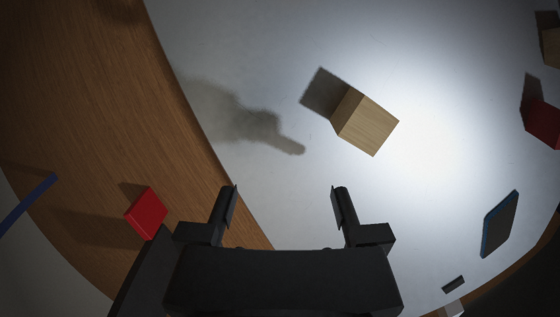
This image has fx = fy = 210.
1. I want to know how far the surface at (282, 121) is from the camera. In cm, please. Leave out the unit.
14.7
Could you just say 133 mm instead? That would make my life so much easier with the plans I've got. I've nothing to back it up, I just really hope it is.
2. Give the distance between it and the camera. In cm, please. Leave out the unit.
14.7
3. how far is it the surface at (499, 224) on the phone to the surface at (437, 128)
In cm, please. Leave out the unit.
25.2
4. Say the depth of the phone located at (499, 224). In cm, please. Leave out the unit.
19.5
